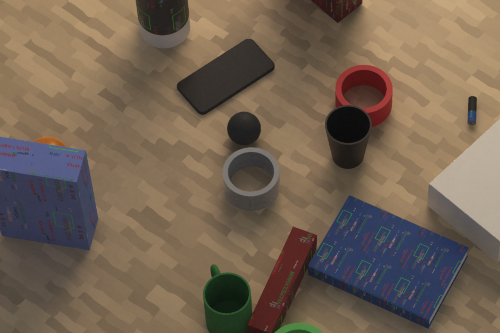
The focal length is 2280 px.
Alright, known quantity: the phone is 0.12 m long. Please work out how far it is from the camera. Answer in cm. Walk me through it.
Real size: about 12.0 cm (your figure)
Opposite edges: (187, 101), (263, 52)
Size in the image = sqrt((263 - 187)^2 + (101 - 52)^2) = 90 px
Depth = focal length * real size / size in the image = 2280 * 12.0 / 90 = 304.0 cm
